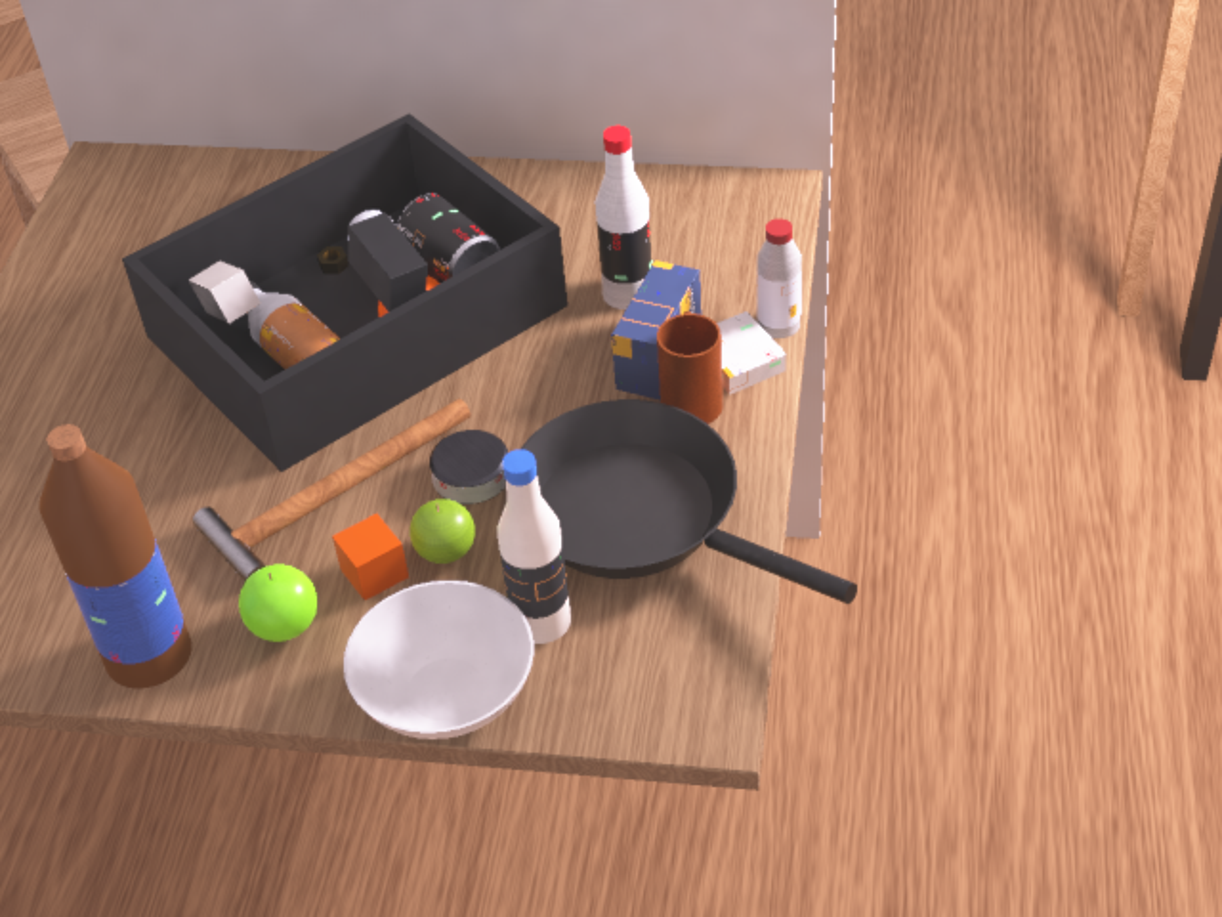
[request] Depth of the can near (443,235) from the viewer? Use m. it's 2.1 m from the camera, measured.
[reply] 2.1 m
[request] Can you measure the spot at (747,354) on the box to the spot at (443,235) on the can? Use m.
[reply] 0.4 m
